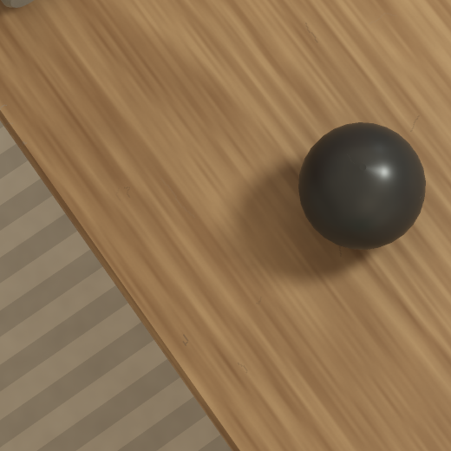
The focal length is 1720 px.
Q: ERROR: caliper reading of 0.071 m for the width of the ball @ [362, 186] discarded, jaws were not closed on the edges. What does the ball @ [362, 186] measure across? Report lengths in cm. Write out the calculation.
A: Distance ≈ 75.4 cm
Opposite edges: (298, 186), (425, 186)
Apparent size = 425 - 298 = 127 px
Physical size = distance × apparent size / focal length = 75.4 × 127 / 1720 = 5.6 cm
